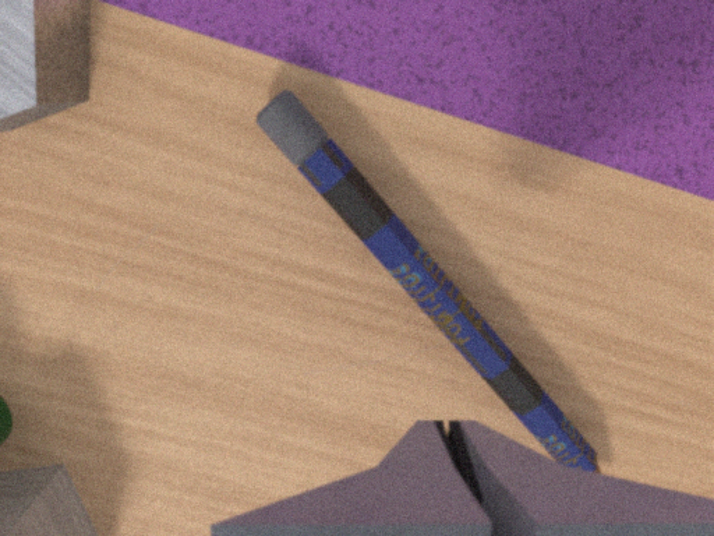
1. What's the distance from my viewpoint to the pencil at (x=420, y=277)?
12.2 cm
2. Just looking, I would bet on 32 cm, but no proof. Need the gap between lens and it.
12.2 cm
